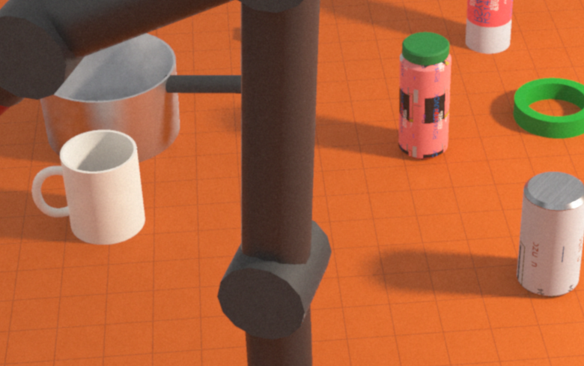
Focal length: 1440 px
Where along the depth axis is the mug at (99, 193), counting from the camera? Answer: It's about 1.58 m away.
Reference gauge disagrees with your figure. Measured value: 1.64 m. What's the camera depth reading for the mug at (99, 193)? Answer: Using the given value, 1.64 m.
